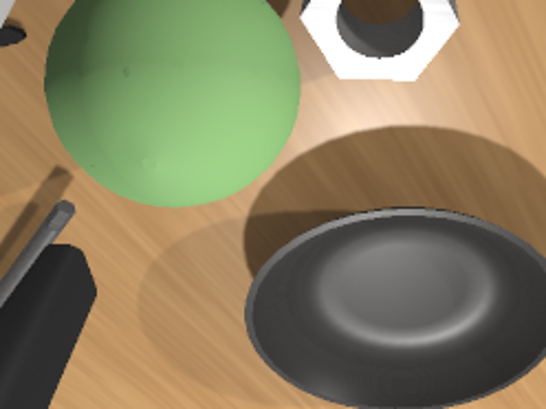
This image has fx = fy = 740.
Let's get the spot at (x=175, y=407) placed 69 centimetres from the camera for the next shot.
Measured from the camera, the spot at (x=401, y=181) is 26.5 centimetres away.
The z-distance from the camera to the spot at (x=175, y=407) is 38 centimetres.
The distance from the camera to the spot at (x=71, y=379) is 37 centimetres.
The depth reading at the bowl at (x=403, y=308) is 30.7 centimetres.
